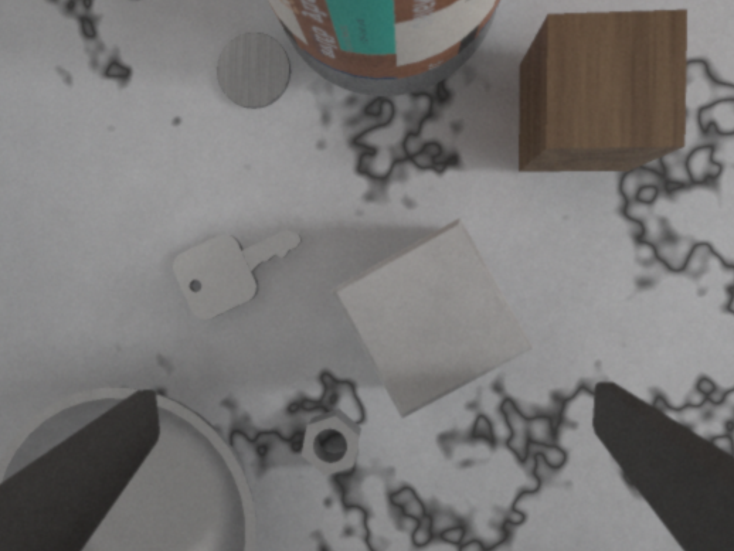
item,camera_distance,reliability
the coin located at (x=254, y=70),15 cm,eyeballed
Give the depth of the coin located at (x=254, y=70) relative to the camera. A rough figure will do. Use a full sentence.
Measured from the camera, the coin located at (x=254, y=70) is 17 cm away.
